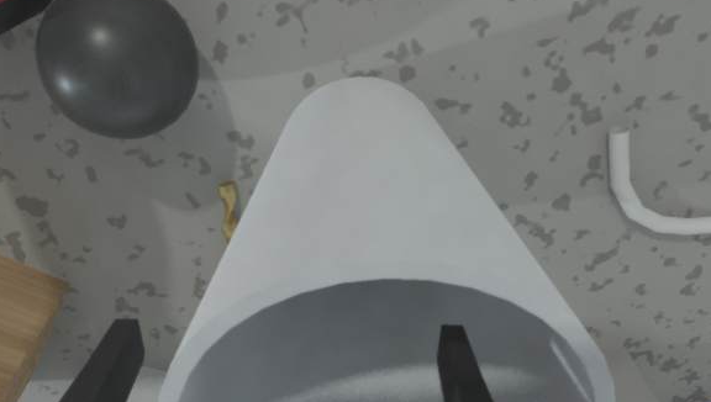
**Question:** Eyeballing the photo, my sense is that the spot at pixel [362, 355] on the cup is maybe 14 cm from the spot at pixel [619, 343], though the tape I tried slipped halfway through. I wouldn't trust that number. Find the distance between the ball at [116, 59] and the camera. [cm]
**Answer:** 13.5

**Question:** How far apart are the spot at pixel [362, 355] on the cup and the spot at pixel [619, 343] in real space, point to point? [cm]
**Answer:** 13.5

